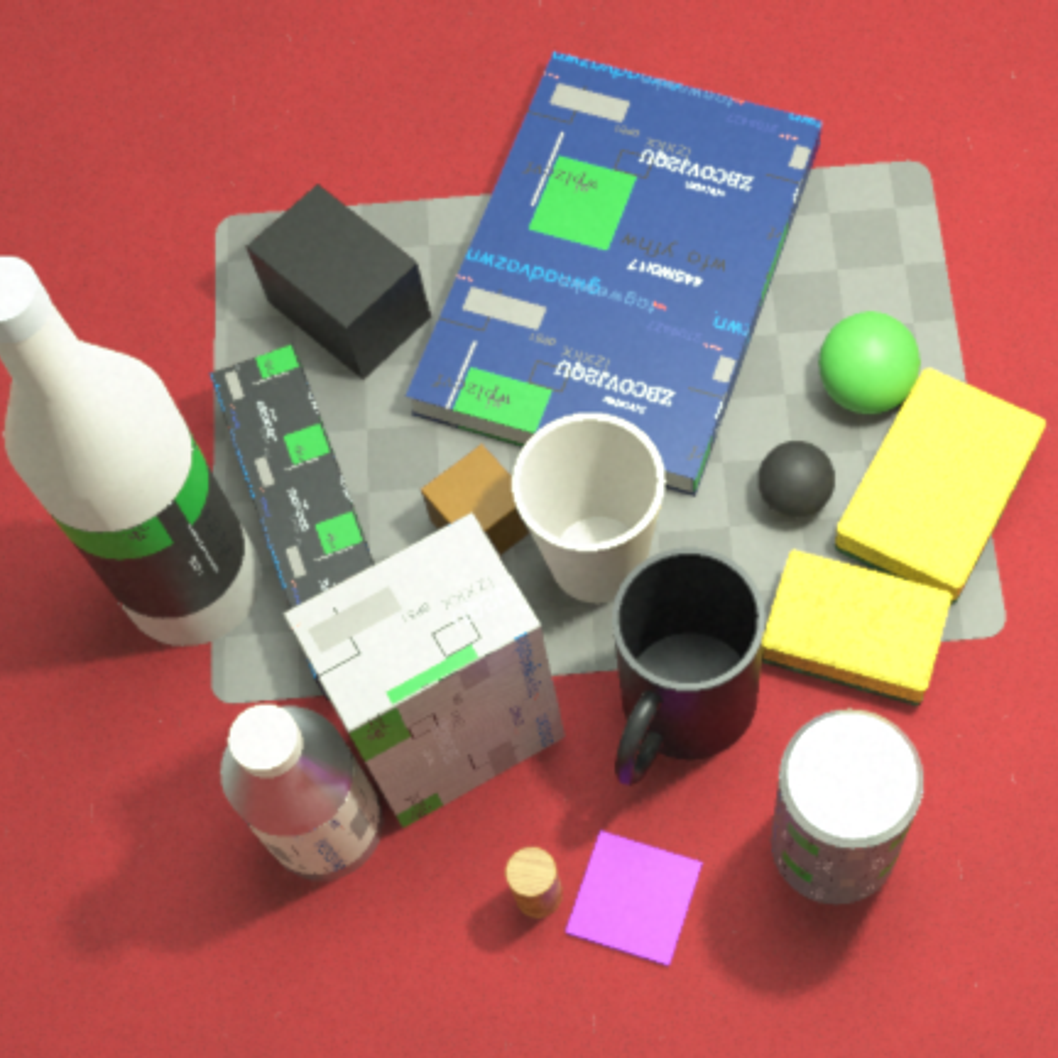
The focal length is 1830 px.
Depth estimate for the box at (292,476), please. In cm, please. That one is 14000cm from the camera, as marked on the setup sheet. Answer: That 14000cm doesn't fit this picture. I'd estimate 98.6cm.
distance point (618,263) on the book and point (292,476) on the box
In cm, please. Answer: 22.5cm
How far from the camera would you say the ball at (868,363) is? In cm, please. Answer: 99.3cm
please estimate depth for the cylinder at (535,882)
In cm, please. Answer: 88.9cm
